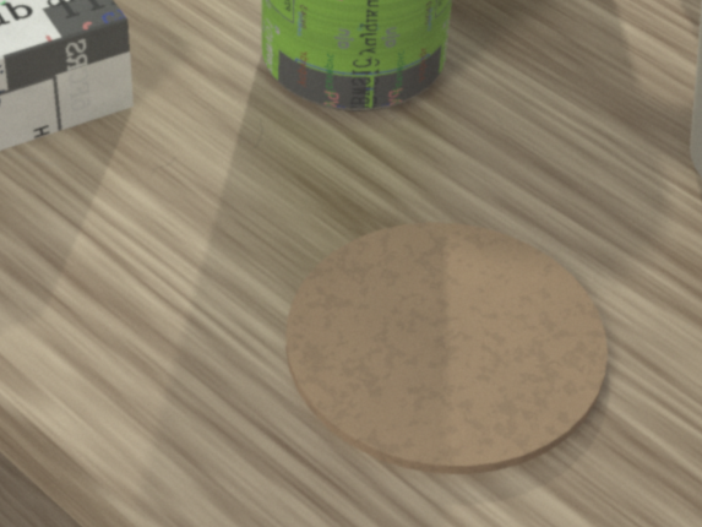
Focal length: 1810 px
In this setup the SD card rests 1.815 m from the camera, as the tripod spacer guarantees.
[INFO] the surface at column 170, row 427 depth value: 0.529 m
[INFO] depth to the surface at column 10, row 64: 0.583 m
